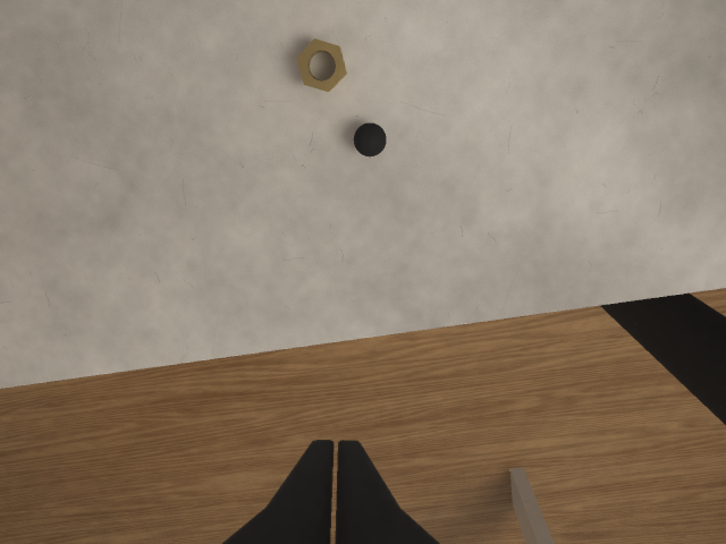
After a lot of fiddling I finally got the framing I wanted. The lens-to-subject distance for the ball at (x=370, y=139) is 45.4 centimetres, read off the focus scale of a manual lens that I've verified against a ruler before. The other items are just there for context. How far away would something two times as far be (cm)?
90.8 centimetres.
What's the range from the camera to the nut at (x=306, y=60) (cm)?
44.1 centimetres.
